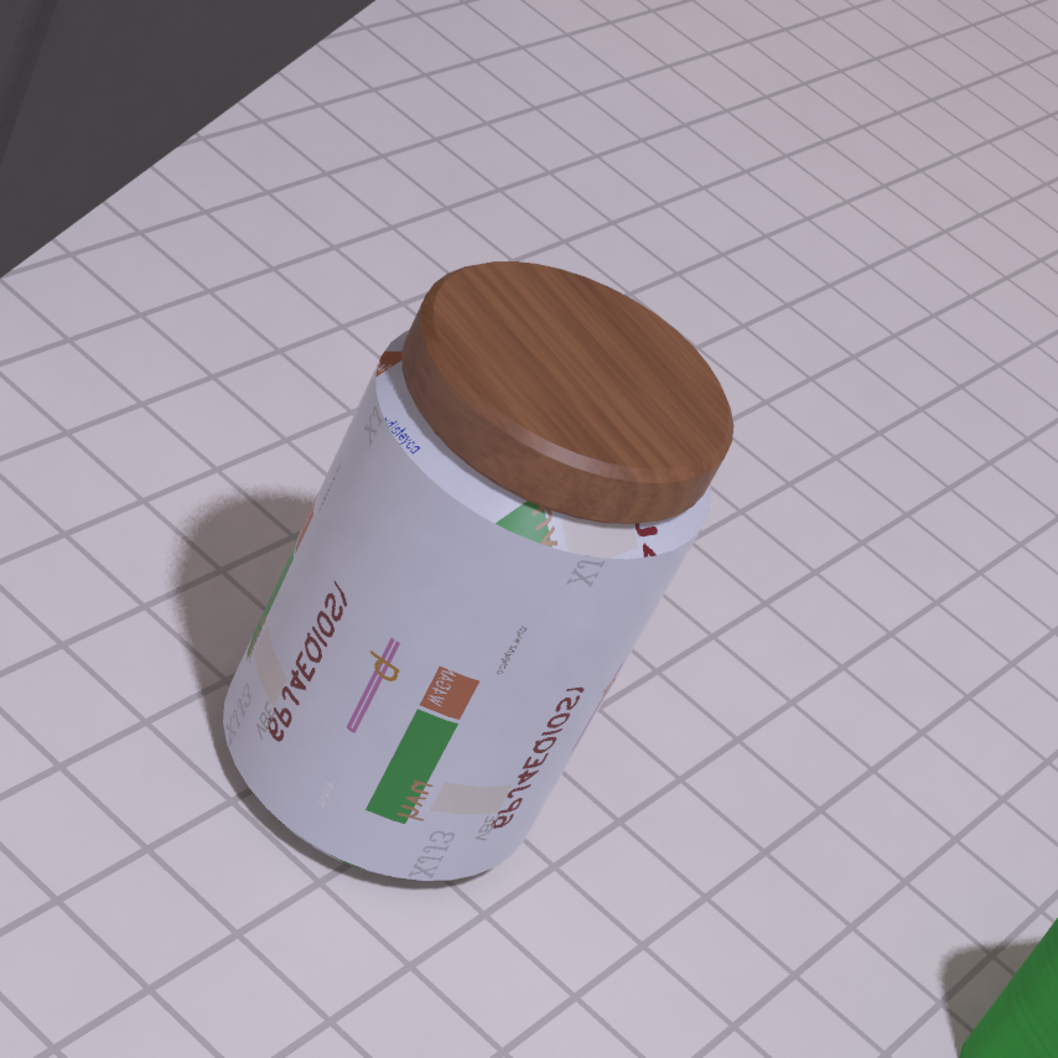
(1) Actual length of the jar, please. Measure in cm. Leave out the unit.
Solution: 13.8
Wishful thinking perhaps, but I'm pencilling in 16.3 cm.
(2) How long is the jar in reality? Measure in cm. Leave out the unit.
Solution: 13.8
